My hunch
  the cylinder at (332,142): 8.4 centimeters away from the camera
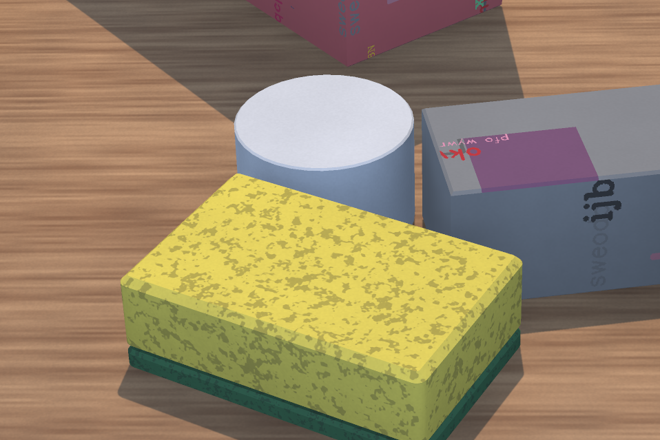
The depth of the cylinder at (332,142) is 55.4 centimeters.
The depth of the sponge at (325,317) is 49.5 centimeters.
